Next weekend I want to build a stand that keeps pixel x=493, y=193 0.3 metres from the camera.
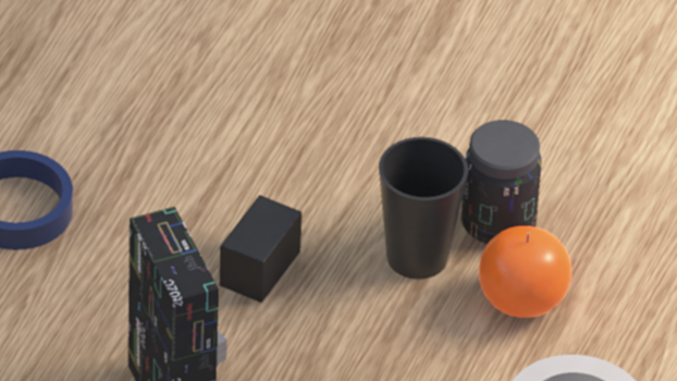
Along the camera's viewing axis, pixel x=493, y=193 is 4.4 metres out.
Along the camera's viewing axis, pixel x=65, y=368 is 4.3 metres out.
